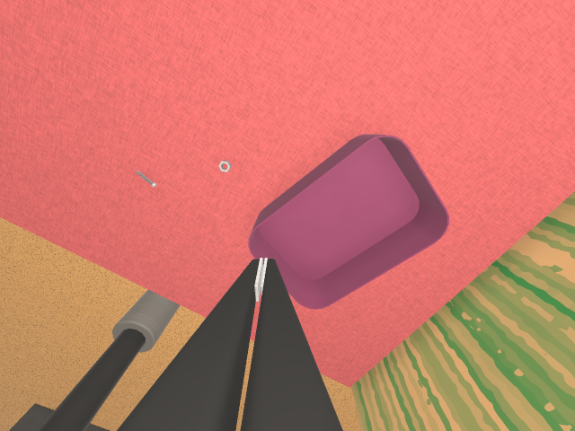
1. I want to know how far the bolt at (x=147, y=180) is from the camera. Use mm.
Around 369 mm
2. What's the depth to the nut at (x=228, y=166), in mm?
Around 355 mm
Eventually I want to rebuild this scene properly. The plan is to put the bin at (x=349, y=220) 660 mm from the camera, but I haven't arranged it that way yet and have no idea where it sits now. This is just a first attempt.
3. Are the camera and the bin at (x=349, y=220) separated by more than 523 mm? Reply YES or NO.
NO
